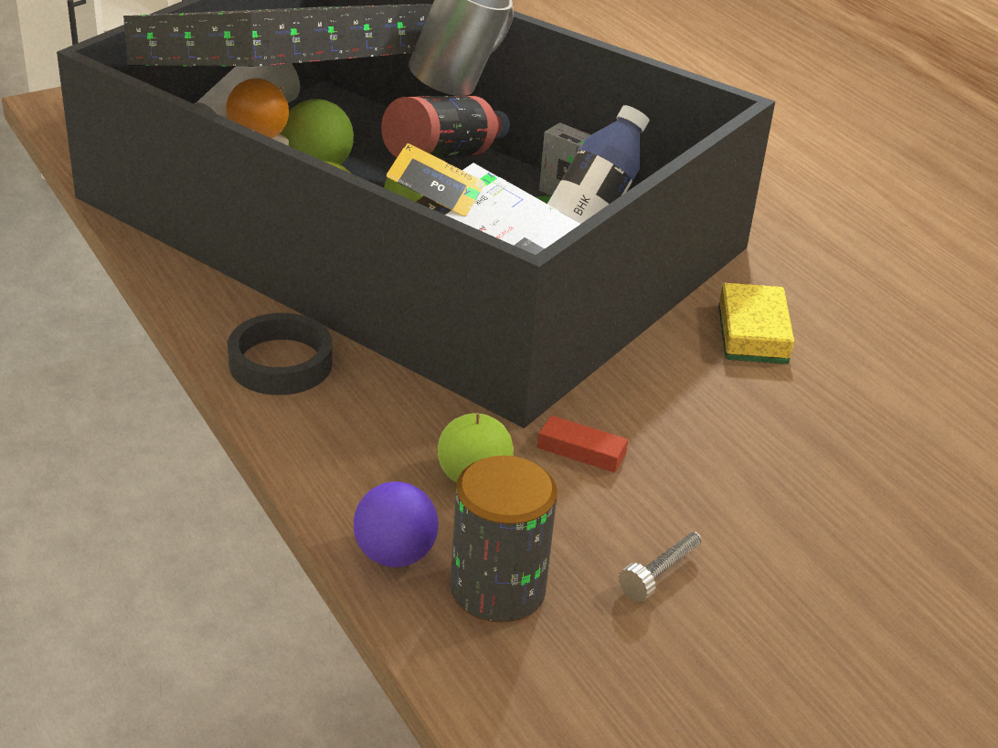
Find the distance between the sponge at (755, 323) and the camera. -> Close to 140 cm.
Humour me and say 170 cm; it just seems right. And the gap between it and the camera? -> The sponge at (755, 323) sits about 140 cm away.
